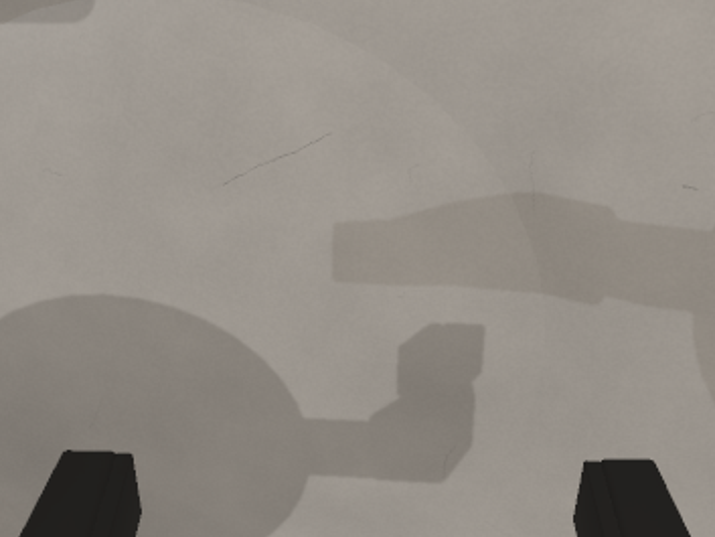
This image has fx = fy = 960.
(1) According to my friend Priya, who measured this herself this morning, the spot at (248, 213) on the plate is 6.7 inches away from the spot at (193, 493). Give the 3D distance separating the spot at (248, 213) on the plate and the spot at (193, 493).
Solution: 6.7 inches
